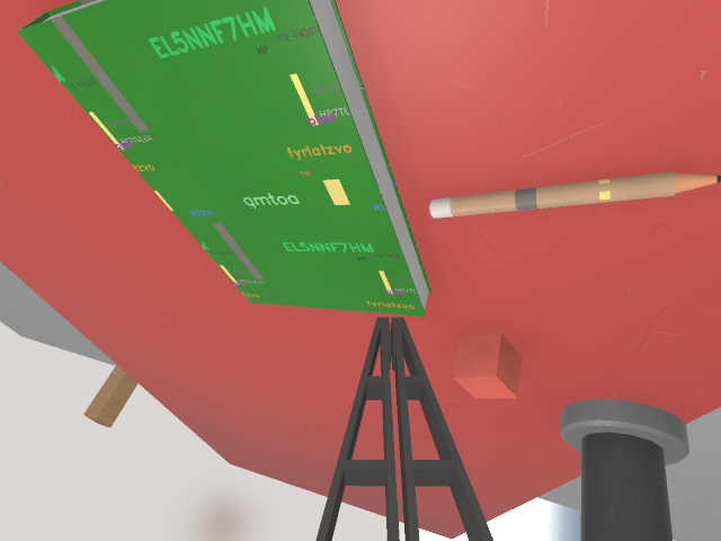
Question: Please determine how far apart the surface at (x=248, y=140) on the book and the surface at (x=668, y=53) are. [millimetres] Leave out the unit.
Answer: 167

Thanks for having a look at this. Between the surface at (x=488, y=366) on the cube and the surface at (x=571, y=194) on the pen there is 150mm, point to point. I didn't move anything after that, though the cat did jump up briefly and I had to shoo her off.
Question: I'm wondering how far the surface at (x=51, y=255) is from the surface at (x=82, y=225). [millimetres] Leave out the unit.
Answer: 109

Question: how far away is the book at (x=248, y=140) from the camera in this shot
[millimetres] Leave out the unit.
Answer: 208

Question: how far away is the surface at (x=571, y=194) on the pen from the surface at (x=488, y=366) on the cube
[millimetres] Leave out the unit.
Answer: 150

